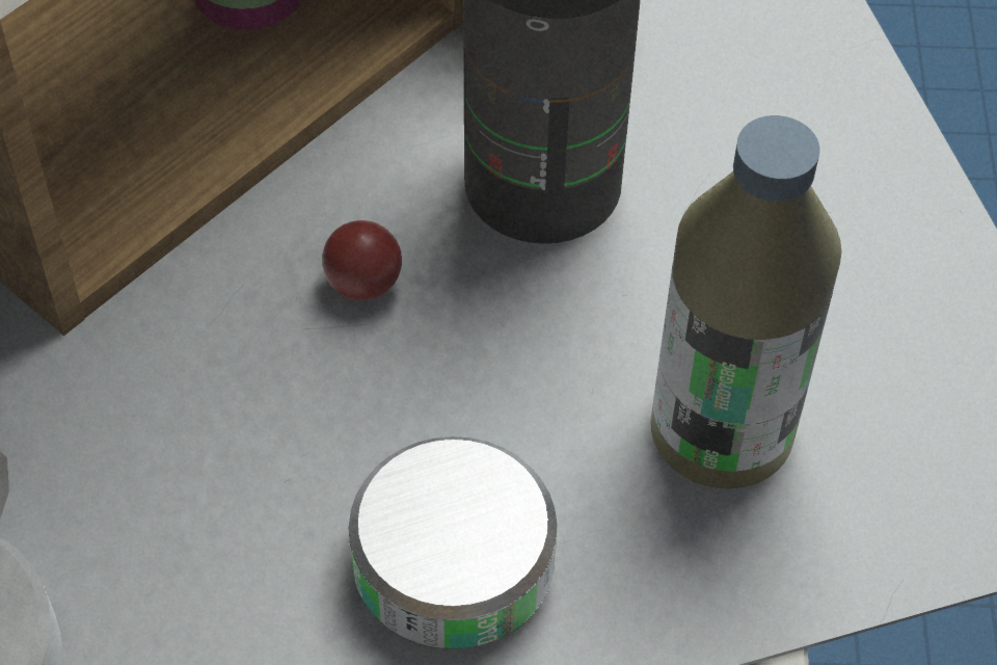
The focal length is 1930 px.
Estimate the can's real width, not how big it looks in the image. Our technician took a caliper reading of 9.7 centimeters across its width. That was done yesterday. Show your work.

Actual size = 9.7 cm (given)
There's nothing to calculate: the width is 9.7 cm.
